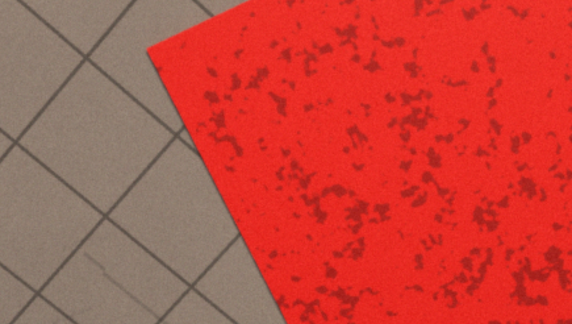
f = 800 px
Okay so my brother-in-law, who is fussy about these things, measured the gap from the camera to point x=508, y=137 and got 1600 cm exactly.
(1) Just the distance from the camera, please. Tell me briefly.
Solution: About 13.2 cm, going by the photo. Is 1600 cm a typo?
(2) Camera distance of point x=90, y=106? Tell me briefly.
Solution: 13.8 cm from the camera.
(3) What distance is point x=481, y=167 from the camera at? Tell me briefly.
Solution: 13.4 cm from the camera.
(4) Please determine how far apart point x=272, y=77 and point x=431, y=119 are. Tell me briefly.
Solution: It comes to 2.7 cm.
